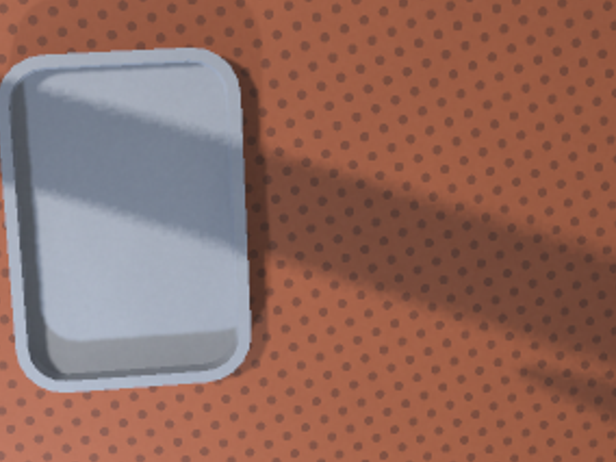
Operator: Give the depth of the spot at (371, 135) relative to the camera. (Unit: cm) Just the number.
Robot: 41.5
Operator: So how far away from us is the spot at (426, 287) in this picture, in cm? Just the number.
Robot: 43.8
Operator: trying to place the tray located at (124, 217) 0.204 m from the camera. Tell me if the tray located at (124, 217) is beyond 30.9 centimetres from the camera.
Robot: yes
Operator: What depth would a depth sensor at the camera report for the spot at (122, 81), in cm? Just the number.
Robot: 37
